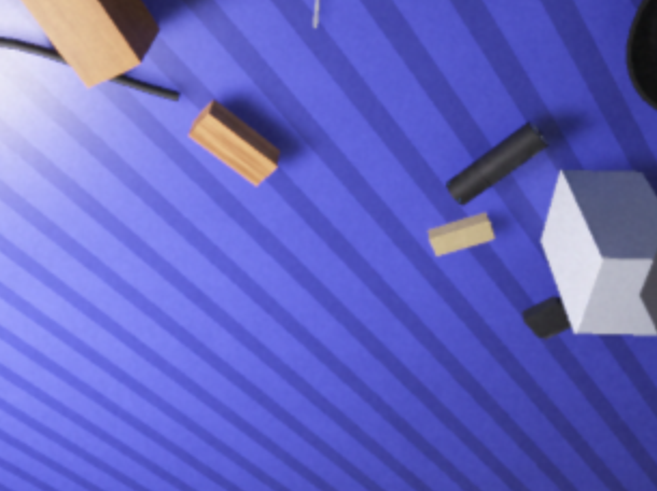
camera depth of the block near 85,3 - 34 centimeters
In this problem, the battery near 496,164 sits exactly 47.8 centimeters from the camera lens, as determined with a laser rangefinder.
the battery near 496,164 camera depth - 47.8 centimeters
